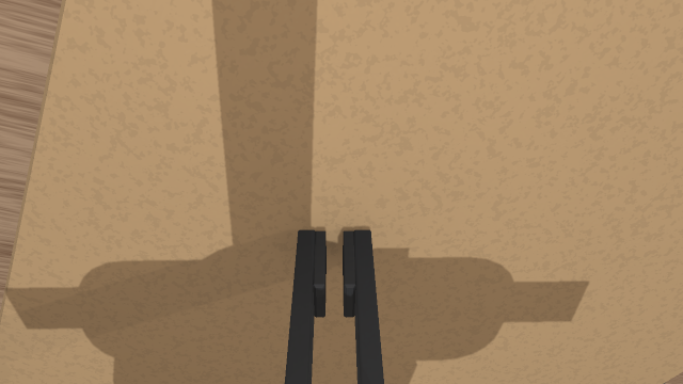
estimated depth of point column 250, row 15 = 3 inches
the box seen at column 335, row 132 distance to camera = 3.5 inches
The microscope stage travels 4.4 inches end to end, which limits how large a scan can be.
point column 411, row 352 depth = 5.2 inches
